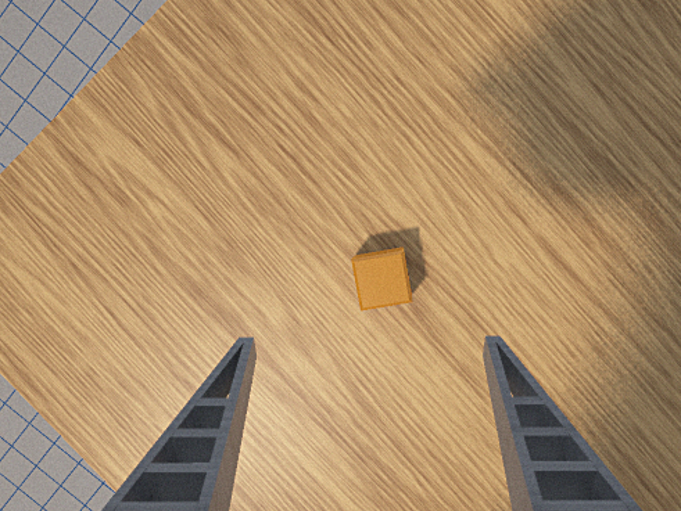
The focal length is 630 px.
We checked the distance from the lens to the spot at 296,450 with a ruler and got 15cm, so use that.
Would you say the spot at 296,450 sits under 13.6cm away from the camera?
no
